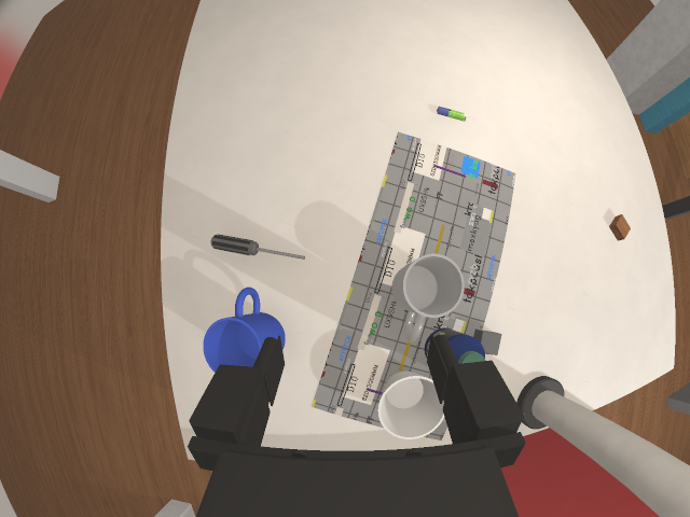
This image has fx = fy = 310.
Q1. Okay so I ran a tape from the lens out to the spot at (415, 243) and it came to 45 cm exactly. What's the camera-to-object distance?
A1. That's given as 45 cm.

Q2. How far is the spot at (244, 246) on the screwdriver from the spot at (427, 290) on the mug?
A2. Straight line: 27.7 cm.

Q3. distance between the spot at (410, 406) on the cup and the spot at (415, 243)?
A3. I get 24.5 cm.

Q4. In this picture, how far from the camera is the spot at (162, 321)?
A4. The camera is 136.2 cm from the spot at (162, 321).

